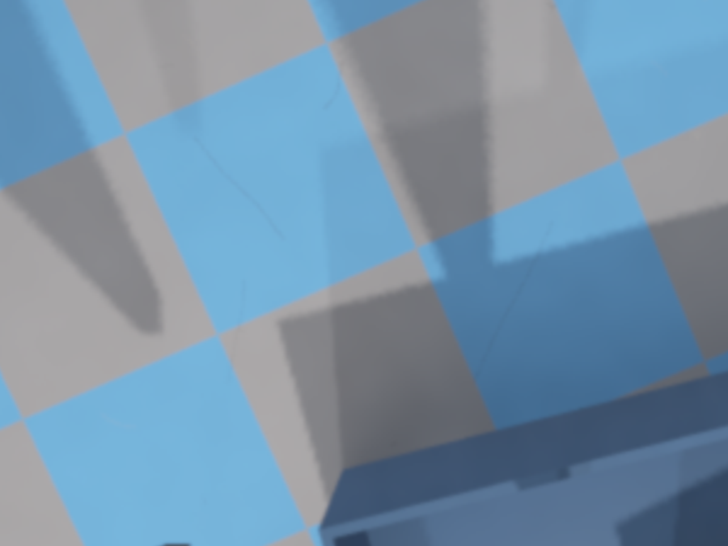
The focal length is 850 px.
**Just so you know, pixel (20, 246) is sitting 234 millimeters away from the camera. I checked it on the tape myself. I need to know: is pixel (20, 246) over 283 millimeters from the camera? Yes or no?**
no

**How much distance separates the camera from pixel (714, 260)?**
Depth: 215 millimeters.

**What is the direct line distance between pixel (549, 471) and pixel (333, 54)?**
It comes to 116 millimeters.

